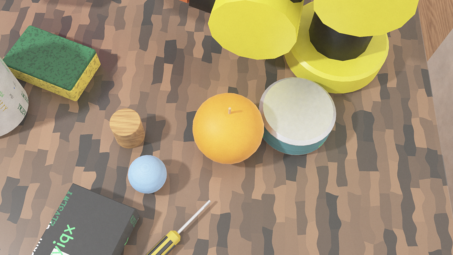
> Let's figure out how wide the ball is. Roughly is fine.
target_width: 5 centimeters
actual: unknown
Approximately 4 centimeters
